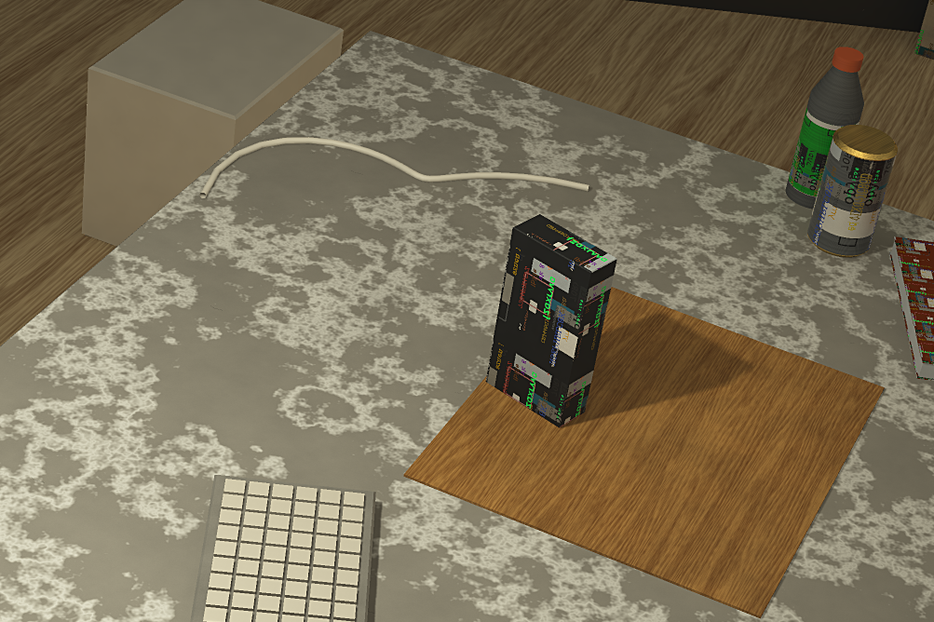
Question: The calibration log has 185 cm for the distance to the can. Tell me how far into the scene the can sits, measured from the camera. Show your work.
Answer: Depth = 185.0 cm (given)
Answer: 185.0 cm
